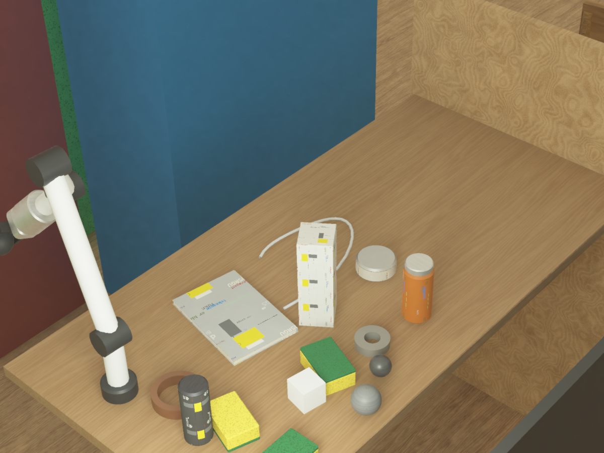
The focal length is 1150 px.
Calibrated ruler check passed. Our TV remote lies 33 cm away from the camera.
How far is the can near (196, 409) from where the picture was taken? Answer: 198 cm
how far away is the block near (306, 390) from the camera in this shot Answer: 207 cm
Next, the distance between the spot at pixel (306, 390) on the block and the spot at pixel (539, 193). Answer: 84 cm
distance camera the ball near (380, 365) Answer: 214 cm
